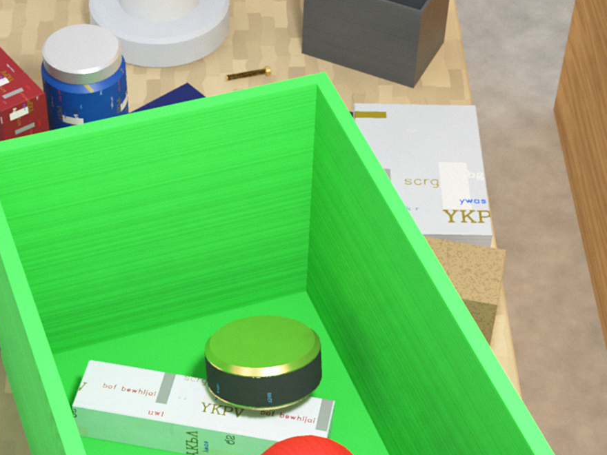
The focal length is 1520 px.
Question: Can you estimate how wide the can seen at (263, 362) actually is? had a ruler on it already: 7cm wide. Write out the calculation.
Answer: Physical size = 7.0 cm (your figure)
So the width is 7.0 cm.
